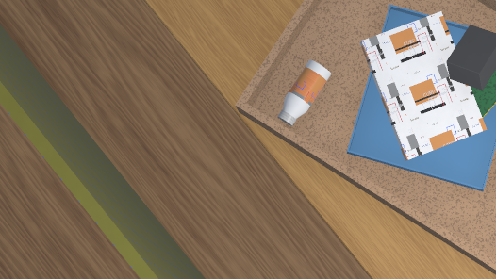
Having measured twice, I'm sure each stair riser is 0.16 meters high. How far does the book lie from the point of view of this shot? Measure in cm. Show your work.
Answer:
Real span ≈ 21.1 cm
Endpoints: (400, 26), (445, 144)
Apparent span = √((445 - 400)² + (144 - 26)²) = 126 px
Focal length ≈ 1700 px
Depth = focal length · real span / apparent span = 1700 · 21.1 / 126 = 284.7 cm
